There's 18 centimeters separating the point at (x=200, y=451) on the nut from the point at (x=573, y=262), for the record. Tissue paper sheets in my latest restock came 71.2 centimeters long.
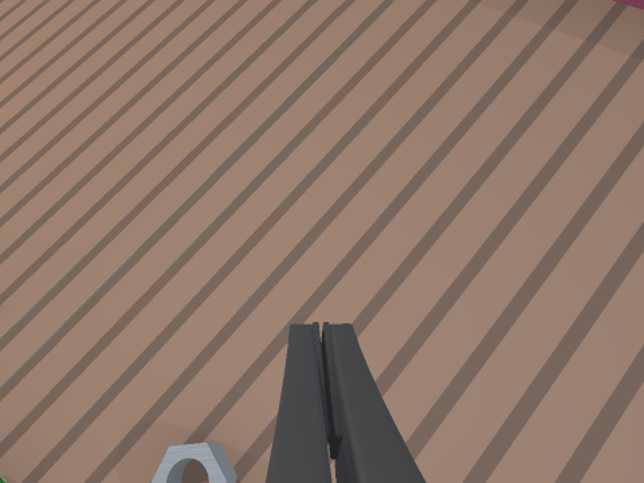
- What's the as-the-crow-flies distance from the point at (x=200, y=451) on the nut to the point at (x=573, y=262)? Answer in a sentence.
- I get 18 centimeters.
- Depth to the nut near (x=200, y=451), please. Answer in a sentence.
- It's 16.3 centimeters away.
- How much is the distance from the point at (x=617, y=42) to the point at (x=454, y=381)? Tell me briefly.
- 20.7 centimeters
